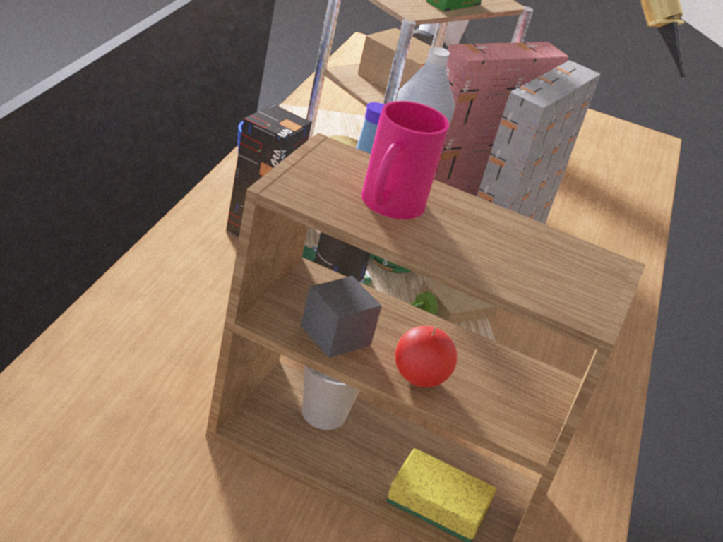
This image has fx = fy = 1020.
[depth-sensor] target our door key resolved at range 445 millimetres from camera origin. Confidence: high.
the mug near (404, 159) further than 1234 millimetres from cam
No
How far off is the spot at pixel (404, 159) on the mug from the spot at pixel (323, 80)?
About 768 millimetres
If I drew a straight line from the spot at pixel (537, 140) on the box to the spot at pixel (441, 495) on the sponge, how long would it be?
About 578 millimetres
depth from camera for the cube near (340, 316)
About 1060 millimetres
